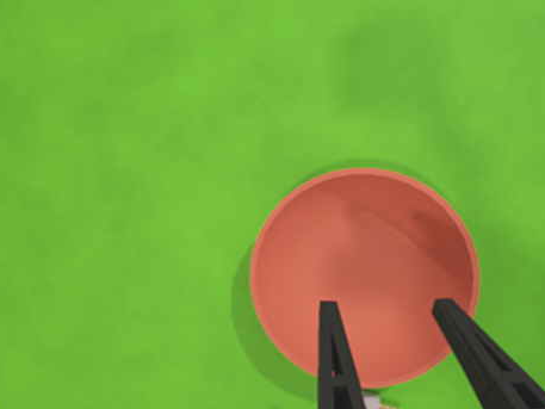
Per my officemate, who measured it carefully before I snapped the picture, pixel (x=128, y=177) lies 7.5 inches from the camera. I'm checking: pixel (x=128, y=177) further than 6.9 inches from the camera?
Yes

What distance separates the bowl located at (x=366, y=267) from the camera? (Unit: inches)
6.8 inches

